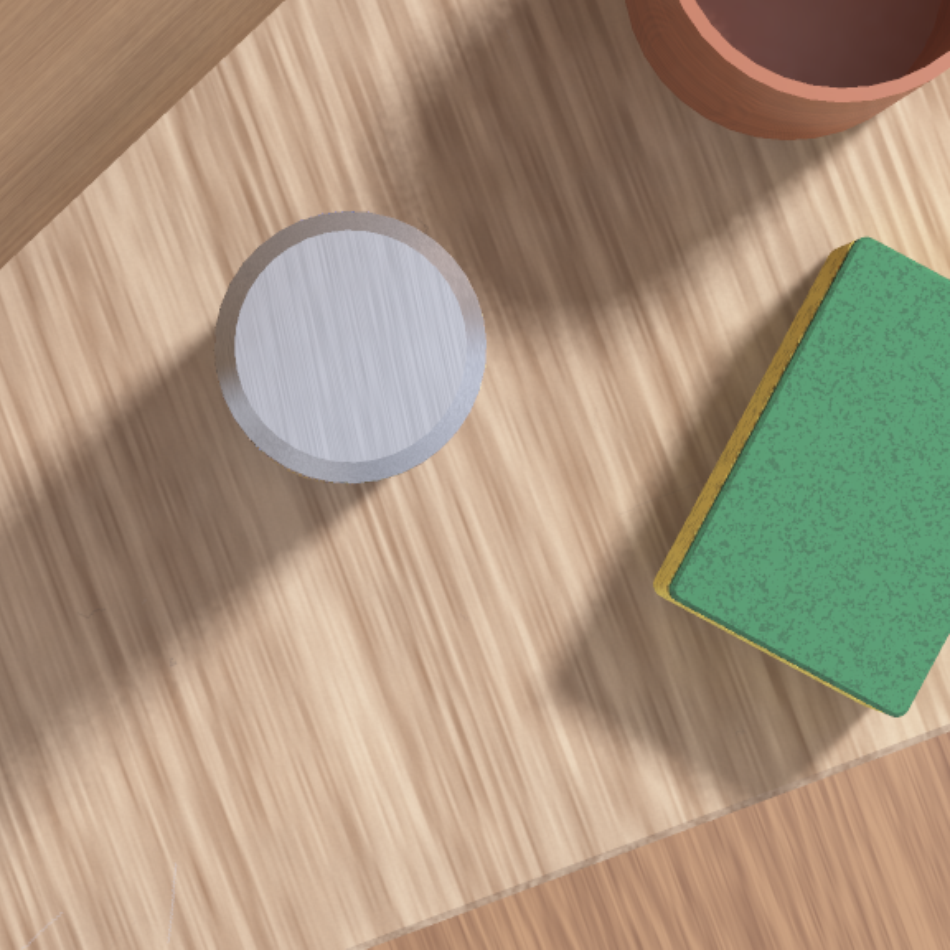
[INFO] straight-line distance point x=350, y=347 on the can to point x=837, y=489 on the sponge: 147mm
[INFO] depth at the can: 664mm
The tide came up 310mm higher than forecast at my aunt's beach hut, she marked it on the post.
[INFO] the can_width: 53mm
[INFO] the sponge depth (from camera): 759mm
